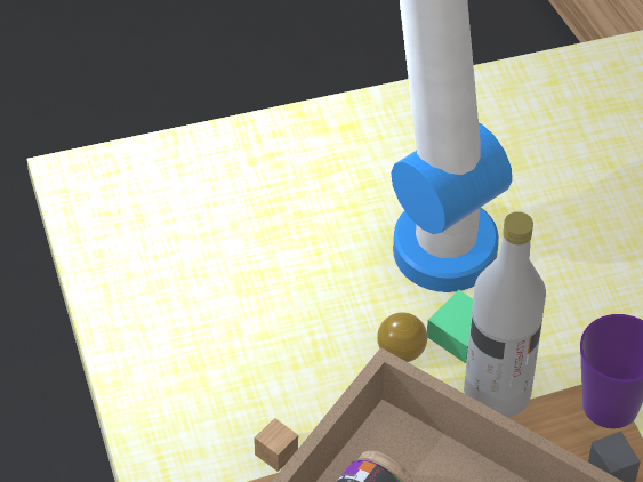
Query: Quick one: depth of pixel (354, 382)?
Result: 260 cm.
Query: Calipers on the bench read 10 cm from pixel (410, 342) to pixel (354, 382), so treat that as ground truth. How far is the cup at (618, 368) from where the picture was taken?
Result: 263 cm.
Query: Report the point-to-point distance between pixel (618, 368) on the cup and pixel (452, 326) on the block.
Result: 19 cm.
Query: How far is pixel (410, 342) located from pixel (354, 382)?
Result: 10 cm.
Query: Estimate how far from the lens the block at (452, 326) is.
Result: 265 cm.
